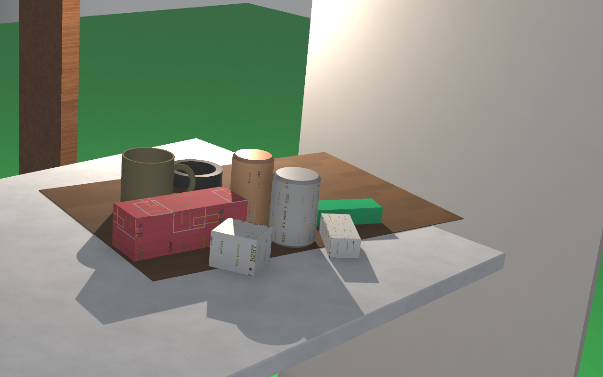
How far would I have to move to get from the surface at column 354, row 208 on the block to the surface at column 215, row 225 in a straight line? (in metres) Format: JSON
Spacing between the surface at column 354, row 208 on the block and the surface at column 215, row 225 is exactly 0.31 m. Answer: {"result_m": 0.31}
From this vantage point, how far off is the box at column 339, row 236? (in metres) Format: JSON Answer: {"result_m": 1.88}
